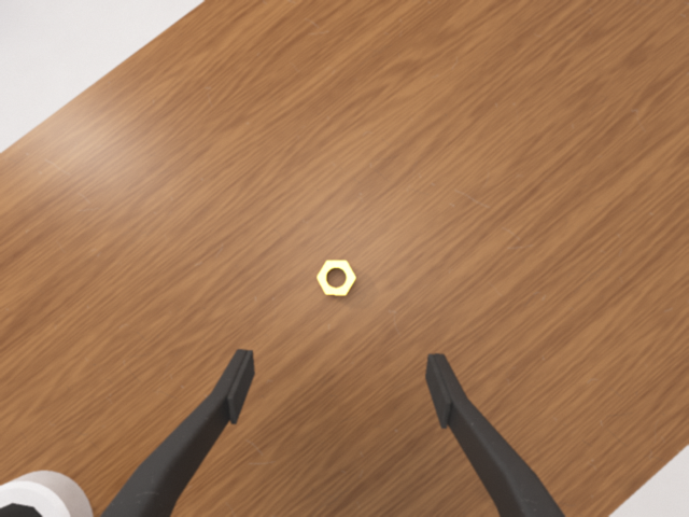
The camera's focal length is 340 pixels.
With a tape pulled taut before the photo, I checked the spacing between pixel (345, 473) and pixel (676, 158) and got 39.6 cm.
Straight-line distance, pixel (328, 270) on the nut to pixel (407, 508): 20.1 cm.
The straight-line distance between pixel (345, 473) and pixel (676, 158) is 39.6 cm.
